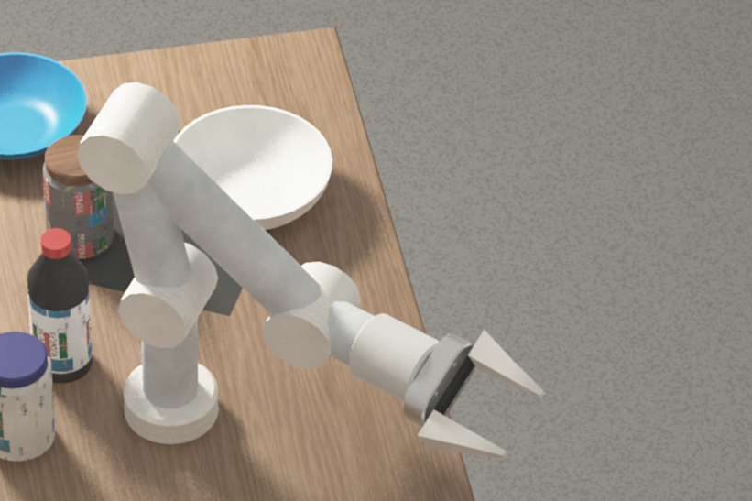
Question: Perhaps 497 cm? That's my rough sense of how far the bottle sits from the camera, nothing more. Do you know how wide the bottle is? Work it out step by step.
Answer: Depth ≈ 385.6 cm
Opposite edges: (28, 308), (89, 304)
Size in pixels = sqrt((89 - 28)^2 + (308 - 304)^2) = 61 px
Focal length ≈ 3800 px
Real size = depth * size in pixels / focal length = 385.6 * 61 / 3800 = 6.2 cm
